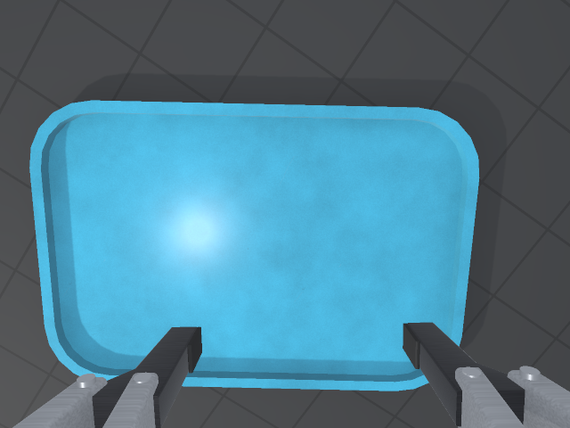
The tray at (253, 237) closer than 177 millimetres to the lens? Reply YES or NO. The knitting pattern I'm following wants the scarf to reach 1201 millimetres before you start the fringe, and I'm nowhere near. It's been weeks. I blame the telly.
NO
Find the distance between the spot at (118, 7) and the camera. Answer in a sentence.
Relative to the camera, the spot at (118, 7) sits at a depth of 240 millimetres.
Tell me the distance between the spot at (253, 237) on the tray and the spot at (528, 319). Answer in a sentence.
From the spot at (253, 237) on the tray to the spot at (528, 319) it is 201 millimetres.
